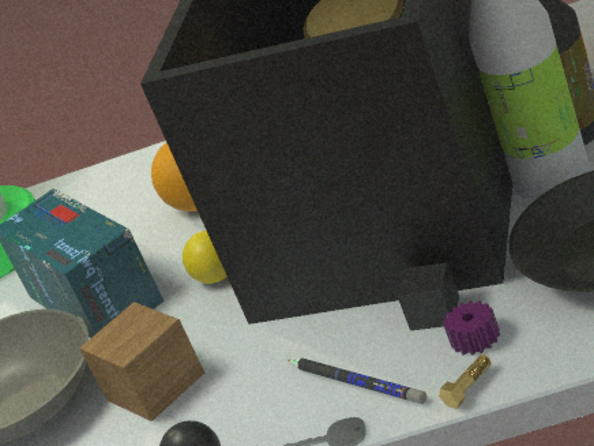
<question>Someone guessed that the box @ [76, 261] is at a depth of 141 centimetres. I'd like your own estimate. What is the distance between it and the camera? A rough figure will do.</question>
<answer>Estimated at 117 centimetres.</answer>
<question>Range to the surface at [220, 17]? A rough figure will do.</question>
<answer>I'd say 118 centimetres.</answer>
